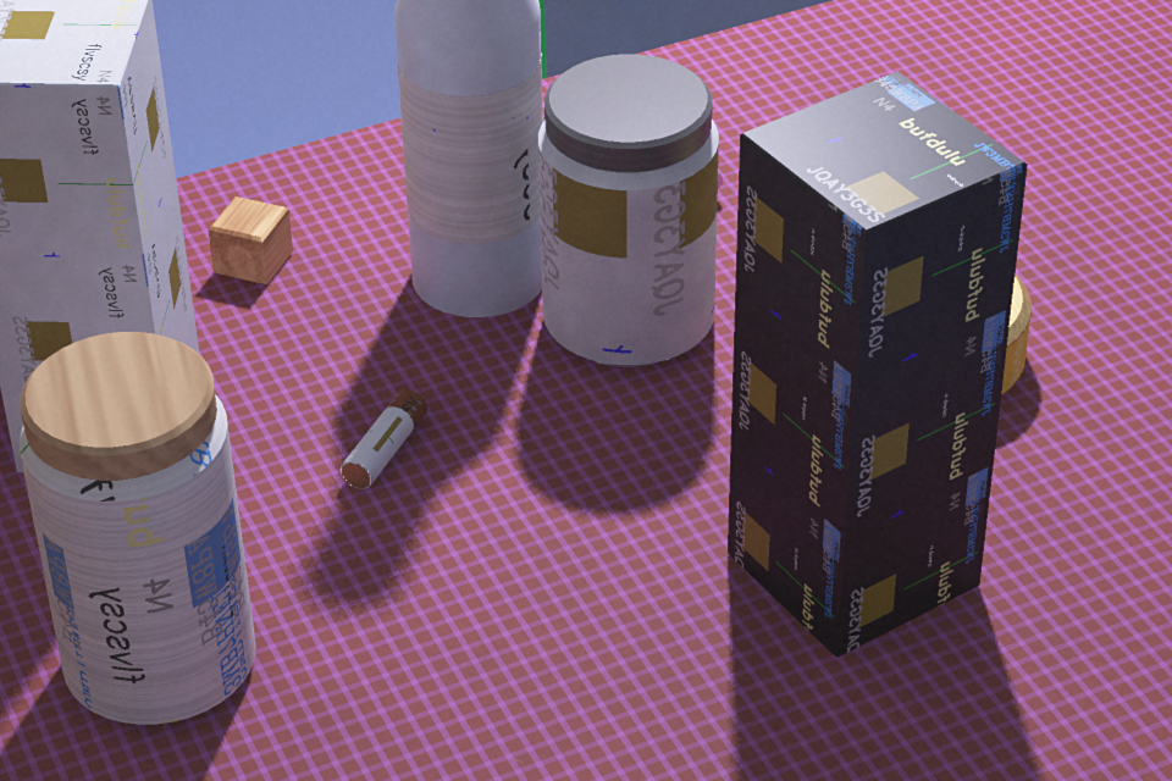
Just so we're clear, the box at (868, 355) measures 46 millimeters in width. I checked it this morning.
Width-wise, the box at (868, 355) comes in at 46 millimeters.
